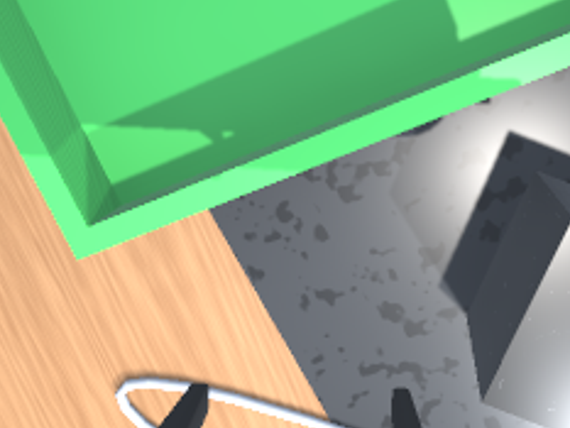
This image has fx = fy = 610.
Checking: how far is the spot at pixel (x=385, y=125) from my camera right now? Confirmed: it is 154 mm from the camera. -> 154 mm
